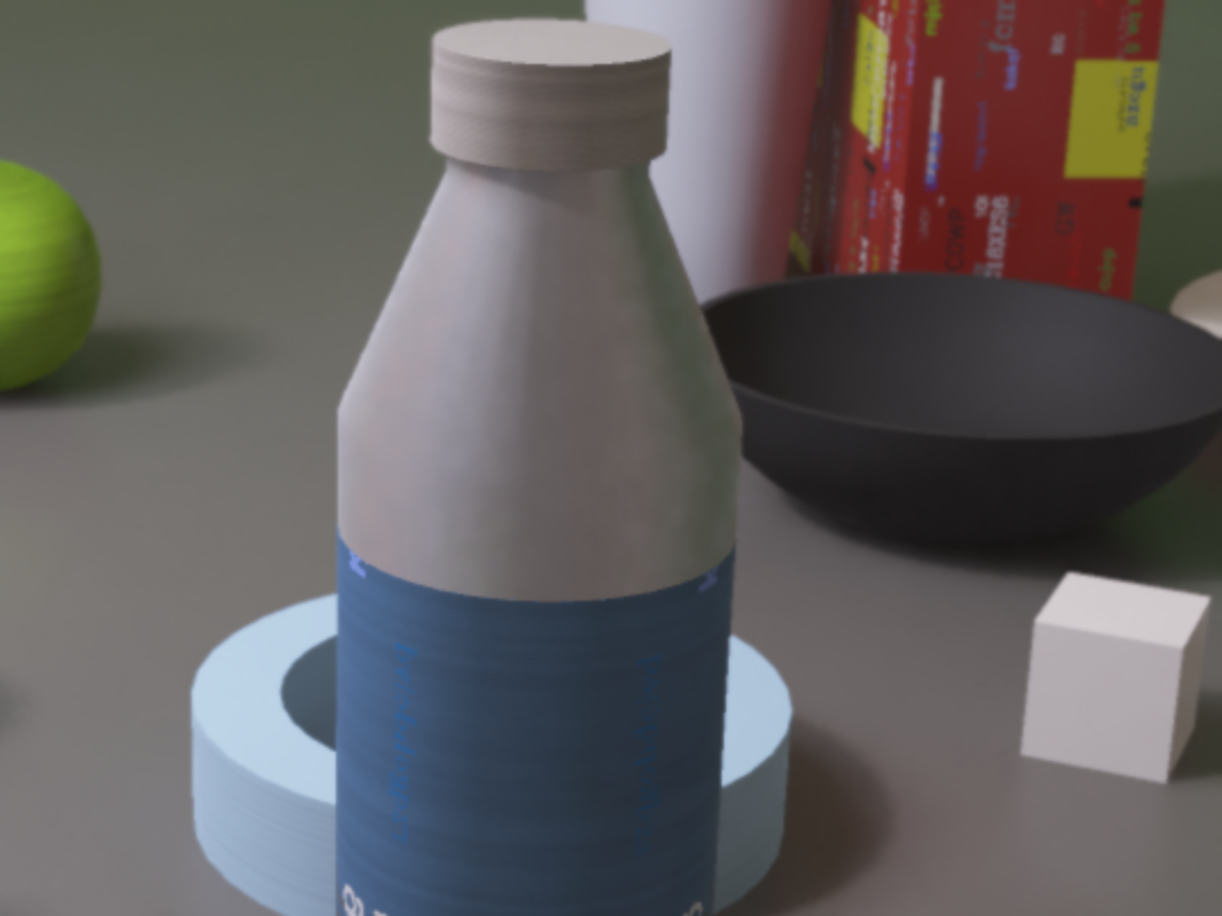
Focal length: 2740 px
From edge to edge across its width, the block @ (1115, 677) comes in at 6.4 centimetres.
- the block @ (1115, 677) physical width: 6.4 centimetres.
